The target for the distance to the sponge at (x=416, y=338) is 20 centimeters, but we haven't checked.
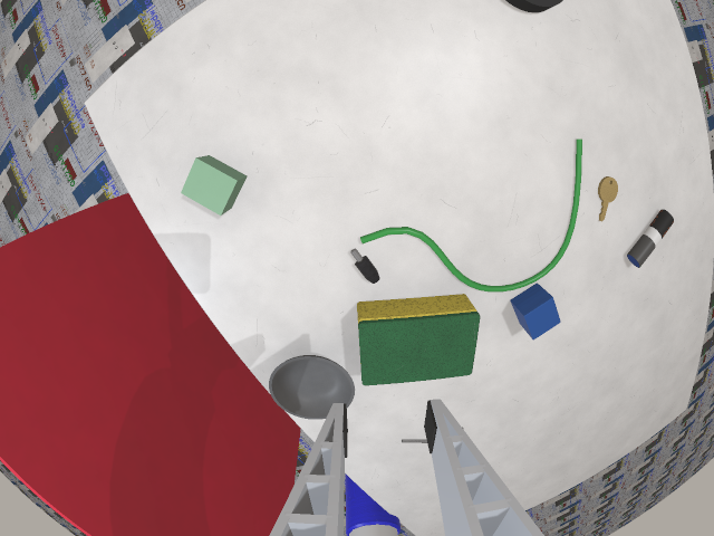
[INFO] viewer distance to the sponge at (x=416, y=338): 26.7 centimeters
